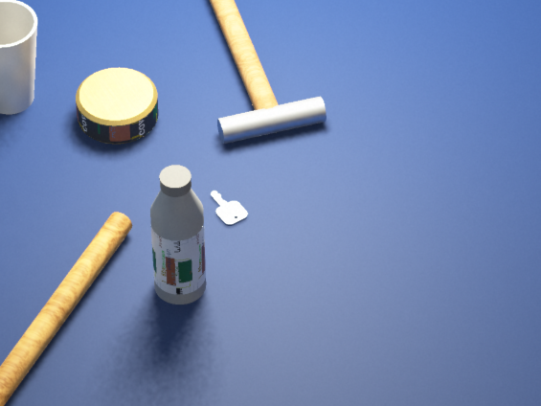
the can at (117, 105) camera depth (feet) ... 10
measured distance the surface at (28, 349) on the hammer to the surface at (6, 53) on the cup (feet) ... 1
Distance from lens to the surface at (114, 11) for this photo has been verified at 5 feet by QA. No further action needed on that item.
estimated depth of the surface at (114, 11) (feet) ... 5
